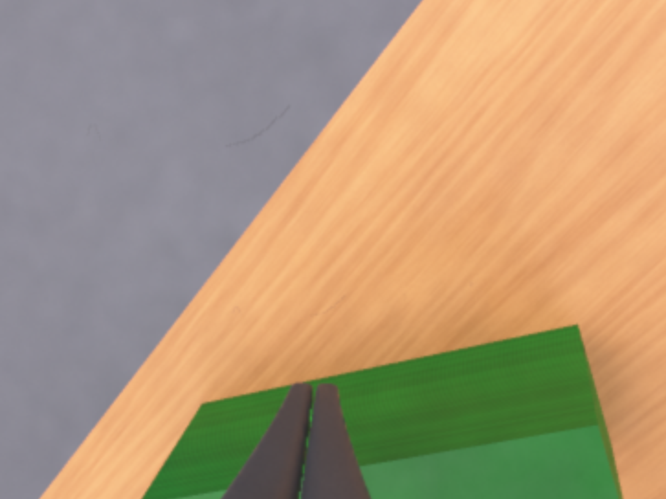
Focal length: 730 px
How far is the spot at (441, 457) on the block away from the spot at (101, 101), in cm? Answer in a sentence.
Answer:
It comes to 13.3 centimetres.
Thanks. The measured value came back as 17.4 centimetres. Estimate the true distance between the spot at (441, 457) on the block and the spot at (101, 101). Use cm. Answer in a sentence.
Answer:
It's 17.4 centimetres, as stated.
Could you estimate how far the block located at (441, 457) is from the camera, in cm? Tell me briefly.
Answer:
22.9 centimetres.
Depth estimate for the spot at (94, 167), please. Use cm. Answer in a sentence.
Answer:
That's 28.4 centimetres.
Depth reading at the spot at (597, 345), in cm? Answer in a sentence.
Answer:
The depth is 26.9 centimetres.
